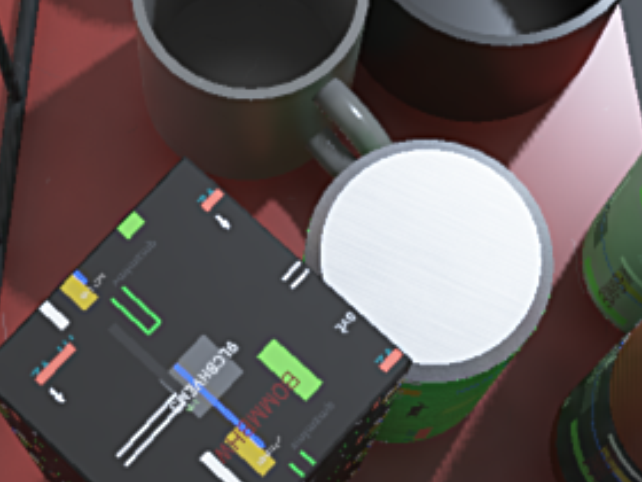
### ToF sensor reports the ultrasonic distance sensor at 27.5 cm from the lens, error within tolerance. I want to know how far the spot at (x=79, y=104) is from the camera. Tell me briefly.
I'd say 66.6 cm.

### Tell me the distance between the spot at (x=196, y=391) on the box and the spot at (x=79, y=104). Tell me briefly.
Looks like 23.6 cm.

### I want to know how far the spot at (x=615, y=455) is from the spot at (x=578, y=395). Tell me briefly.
About 4.8 cm, straight-line.

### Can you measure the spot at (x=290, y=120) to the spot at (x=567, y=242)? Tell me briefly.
I get 11.2 cm.

